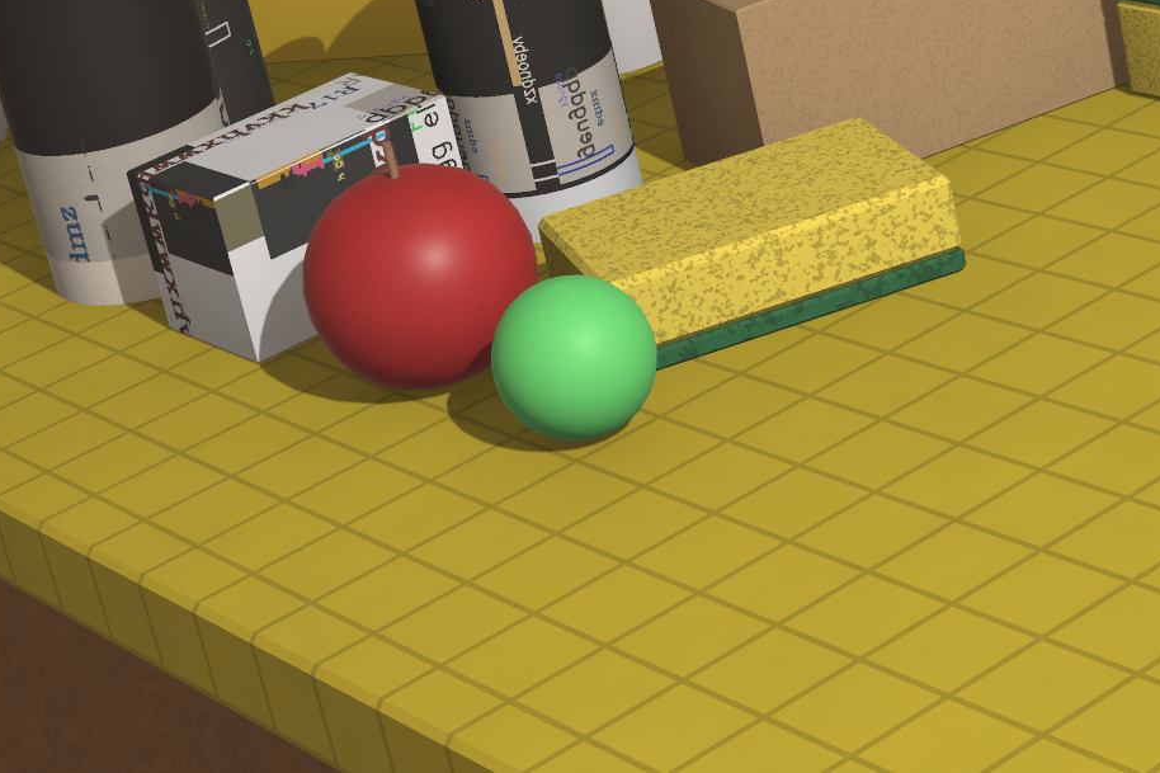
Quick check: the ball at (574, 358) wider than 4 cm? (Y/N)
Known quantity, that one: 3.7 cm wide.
N
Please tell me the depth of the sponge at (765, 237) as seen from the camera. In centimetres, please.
76.5 cm
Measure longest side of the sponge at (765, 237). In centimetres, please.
8.4 cm
